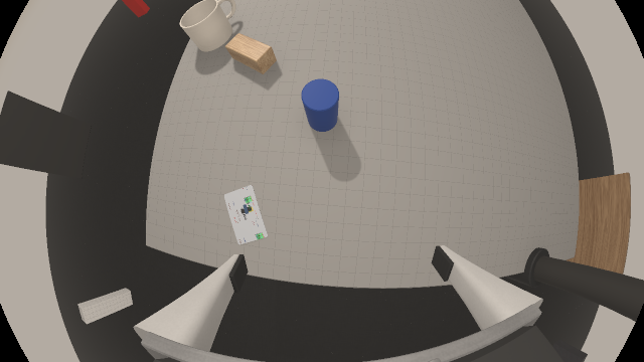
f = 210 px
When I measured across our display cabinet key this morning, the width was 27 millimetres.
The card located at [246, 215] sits 322 millimetres from the camera.
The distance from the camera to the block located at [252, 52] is 309 millimetres.
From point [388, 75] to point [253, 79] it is 246 millimetres.
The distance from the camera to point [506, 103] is 325 millimetres.
